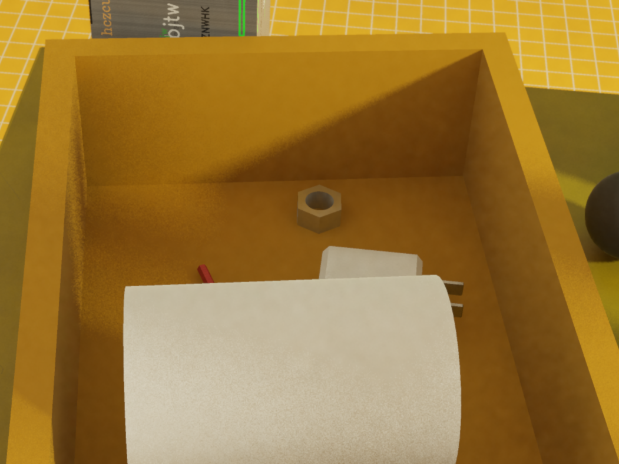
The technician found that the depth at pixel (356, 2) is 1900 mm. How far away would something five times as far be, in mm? 9500
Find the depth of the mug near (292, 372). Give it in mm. 329
